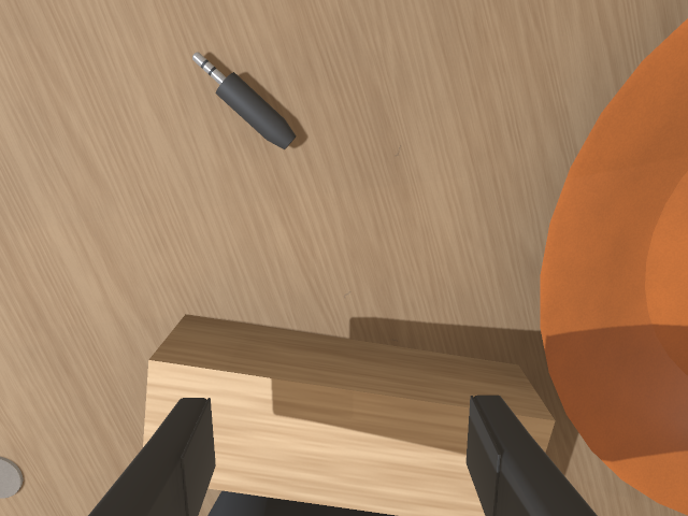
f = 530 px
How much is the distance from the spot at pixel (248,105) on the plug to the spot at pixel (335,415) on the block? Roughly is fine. I get 11 cm.
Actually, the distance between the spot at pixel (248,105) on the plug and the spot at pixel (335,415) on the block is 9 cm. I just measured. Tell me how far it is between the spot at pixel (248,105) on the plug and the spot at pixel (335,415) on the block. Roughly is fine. I get 9 cm.
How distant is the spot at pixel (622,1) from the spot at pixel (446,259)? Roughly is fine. 9 cm
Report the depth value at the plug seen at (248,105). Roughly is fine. 15 cm.
